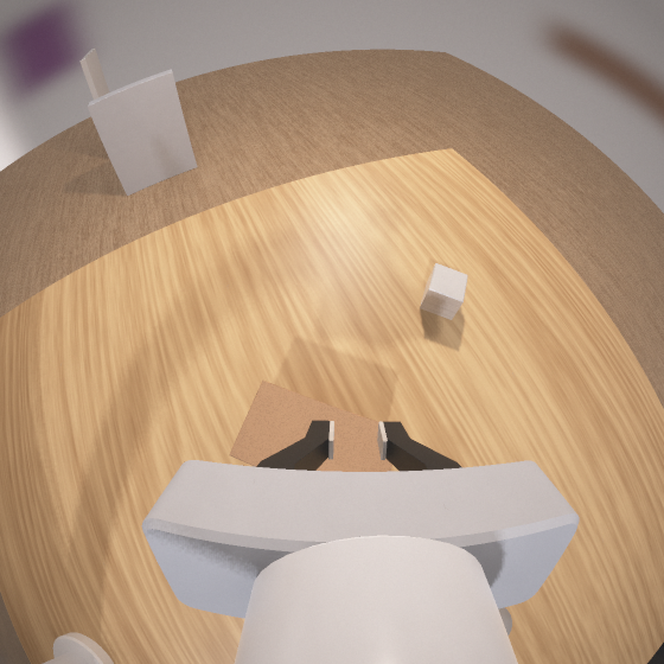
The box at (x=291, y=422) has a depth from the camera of 0.236 m.
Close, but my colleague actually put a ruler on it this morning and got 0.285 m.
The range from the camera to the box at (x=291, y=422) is 0.285 m.
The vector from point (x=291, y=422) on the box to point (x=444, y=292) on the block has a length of 0.27 m.
